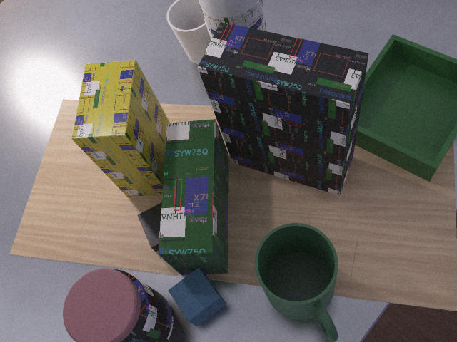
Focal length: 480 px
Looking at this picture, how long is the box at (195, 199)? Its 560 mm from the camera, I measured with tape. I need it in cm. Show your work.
Distance = 56.0 cm (from the question)
Edges: (193, 121), (193, 271)
Apparent size = 271 − 121 = 150 px
Physical size = distance × apparent size ÷ focal length = 56.0 × 150 ÷ 480 = 17.5 cm
